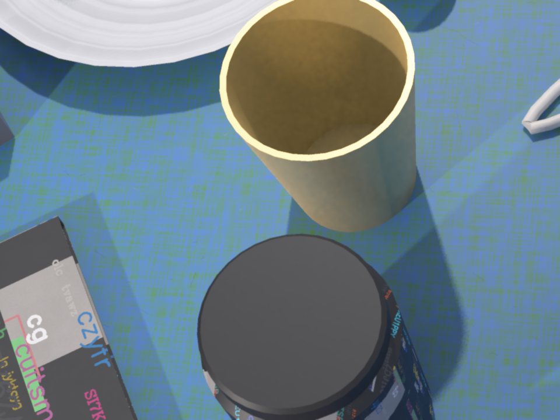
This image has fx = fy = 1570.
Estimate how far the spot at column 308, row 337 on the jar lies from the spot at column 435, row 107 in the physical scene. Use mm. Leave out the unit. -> 221
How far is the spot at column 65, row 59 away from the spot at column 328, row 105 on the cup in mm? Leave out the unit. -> 154
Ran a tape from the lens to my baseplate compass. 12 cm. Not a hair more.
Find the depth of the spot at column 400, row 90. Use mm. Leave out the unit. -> 767
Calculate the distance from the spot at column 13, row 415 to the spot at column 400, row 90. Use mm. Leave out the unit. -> 252
